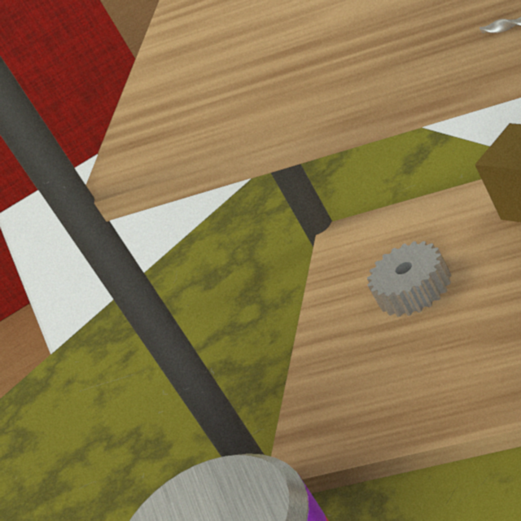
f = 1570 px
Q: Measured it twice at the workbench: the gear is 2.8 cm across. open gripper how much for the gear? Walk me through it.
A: Real size = 2.8 cm (your figure)
So the width is 2.8 cm.
